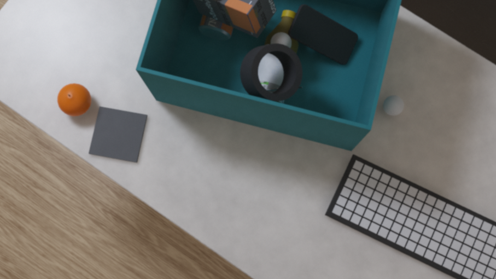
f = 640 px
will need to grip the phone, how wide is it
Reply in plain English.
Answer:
Probably around 2.7 inches.
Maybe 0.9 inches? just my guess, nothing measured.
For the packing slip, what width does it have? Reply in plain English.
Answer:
The phone: about 2.7 inches.
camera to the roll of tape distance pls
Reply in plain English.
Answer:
The roll of tape sits about 45.8 inches away.
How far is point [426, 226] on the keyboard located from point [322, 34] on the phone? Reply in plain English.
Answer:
Estimated: 16.4 inches.
